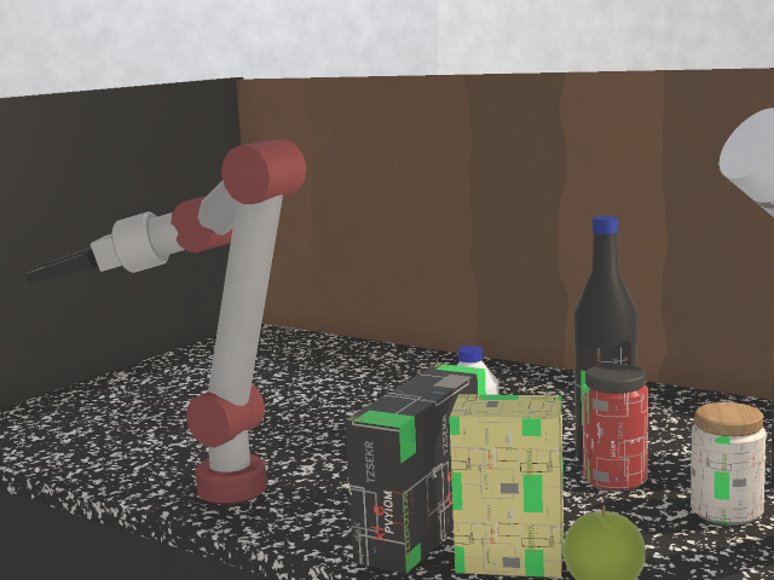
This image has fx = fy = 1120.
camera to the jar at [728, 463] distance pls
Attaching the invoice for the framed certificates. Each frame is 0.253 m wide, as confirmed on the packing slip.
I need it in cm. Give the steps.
Physical span ~ 12.9 cm
Edges: (726, 523), (729, 402)
Apparent span = sqrt((729 - 726)**2 + (523 - 402)**2) = 121 px
Depth = focal length * physical span / apparent span = 1120 * 12.9 / 121 = 119.4 cm
